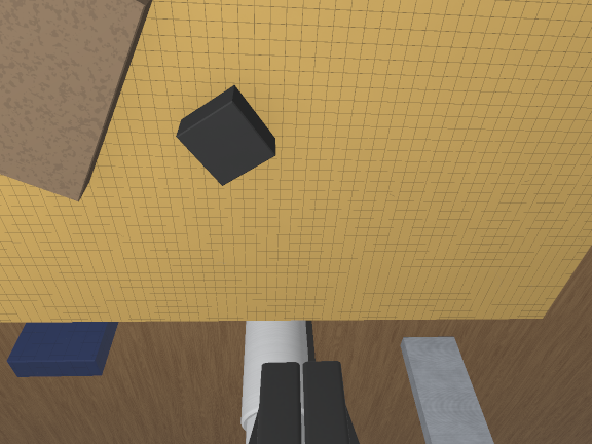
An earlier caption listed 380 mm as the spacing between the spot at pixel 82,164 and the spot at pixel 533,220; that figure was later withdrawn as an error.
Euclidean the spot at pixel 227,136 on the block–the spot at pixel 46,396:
2592 mm
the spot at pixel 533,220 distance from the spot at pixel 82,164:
354 mm
